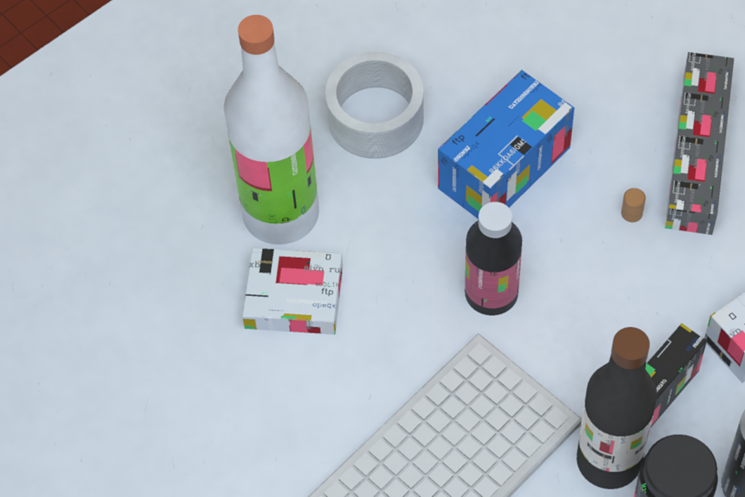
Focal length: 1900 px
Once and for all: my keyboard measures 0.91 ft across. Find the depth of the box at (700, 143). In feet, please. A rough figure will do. 6
